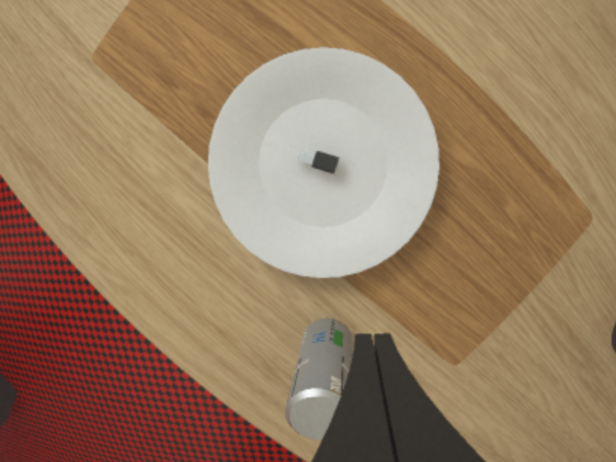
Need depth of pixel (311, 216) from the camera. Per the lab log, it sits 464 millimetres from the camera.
464 millimetres.
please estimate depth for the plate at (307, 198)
460 millimetres.
